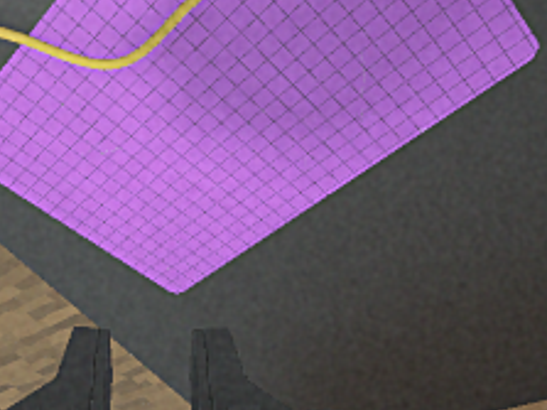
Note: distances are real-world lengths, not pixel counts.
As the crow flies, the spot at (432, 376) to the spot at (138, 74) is 49.7 cm.
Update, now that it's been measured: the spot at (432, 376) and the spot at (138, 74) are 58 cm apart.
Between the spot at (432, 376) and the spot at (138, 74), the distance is 58 cm.
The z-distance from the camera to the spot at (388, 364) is 75.3 cm.
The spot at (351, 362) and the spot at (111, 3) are 54.5 cm apart.
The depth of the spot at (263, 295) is 63.2 cm.
